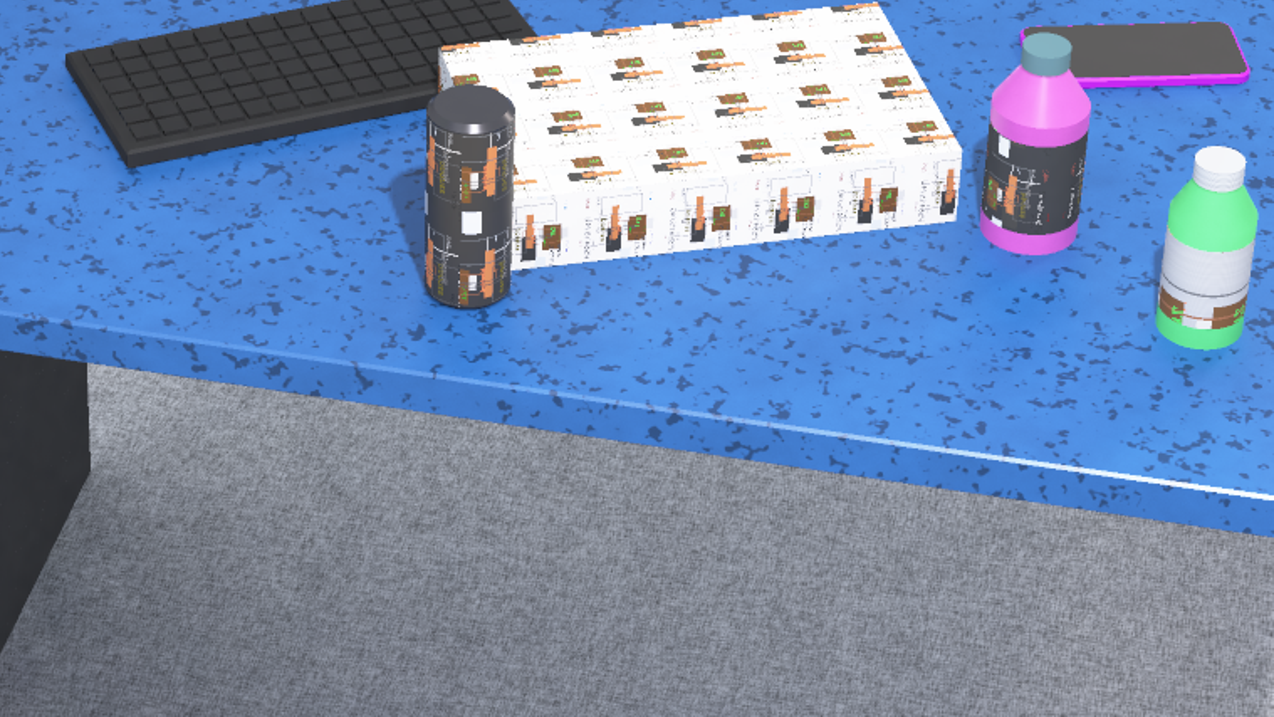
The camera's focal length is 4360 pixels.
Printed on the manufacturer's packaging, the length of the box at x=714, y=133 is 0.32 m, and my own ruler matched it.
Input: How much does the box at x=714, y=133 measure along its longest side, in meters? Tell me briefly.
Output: It's 0.32 m, as stated.
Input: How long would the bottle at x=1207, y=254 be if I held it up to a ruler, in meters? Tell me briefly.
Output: It's 0.15 m long.
